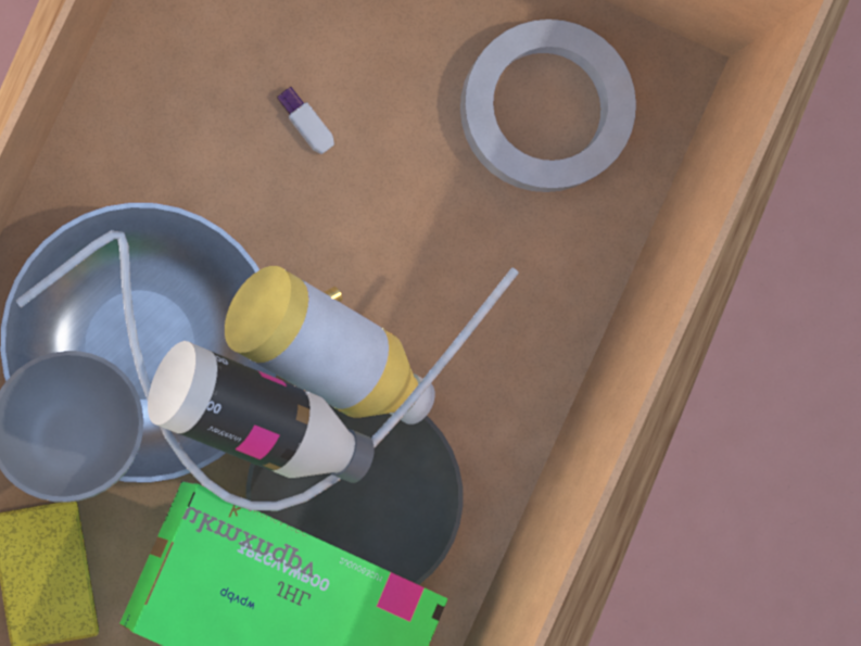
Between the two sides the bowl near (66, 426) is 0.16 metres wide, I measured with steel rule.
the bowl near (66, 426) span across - 0.16 metres
